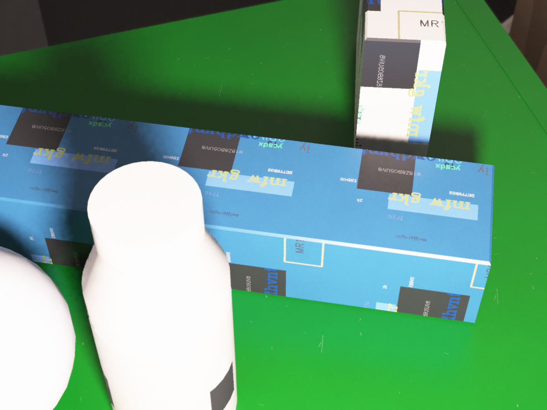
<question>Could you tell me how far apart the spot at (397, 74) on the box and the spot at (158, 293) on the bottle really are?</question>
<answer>about 14.5 cm</answer>
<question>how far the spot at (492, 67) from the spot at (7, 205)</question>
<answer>about 22.5 cm</answer>
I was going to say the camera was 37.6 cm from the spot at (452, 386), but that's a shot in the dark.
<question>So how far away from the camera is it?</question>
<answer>about 34.3 cm</answer>
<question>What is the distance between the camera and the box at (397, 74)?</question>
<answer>about 36.5 cm</answer>
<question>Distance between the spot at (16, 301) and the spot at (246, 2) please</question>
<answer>about 249.8 cm</answer>
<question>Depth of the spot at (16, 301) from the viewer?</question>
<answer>about 29.4 cm</answer>
